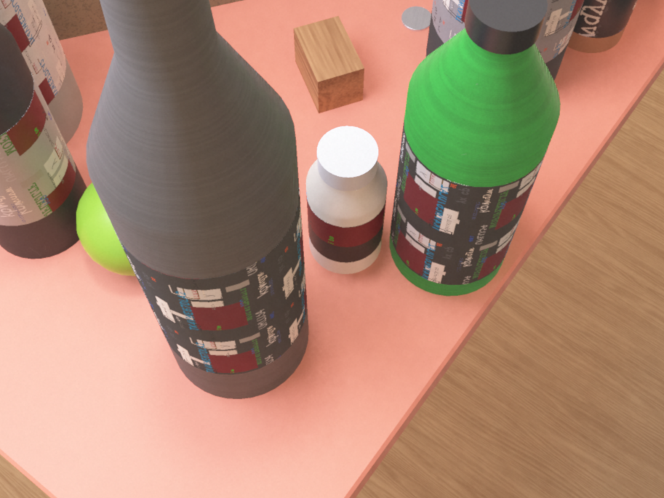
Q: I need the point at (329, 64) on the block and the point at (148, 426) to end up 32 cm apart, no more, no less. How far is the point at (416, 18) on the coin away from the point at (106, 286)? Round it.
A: 27 cm.
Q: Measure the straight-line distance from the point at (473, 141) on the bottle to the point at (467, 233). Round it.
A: 7 cm.
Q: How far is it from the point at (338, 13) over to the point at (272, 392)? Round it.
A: 27 cm.
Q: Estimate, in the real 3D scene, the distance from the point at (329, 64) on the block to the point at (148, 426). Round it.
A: 24 cm.
